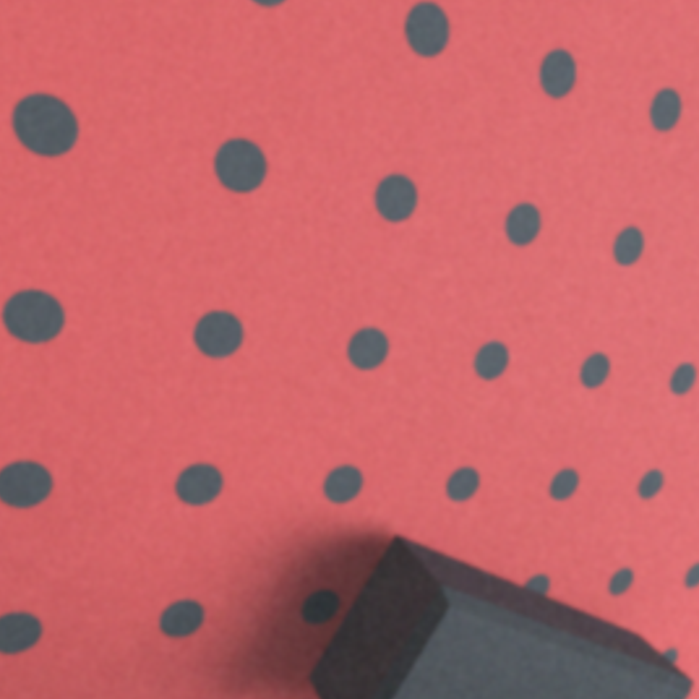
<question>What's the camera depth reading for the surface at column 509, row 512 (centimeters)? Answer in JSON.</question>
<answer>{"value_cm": 10.1}</answer>
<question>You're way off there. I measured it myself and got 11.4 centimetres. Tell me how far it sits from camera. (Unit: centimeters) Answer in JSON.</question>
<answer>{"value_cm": 11.4}</answer>
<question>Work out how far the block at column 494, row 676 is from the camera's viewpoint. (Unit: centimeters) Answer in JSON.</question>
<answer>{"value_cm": 9.8}</answer>
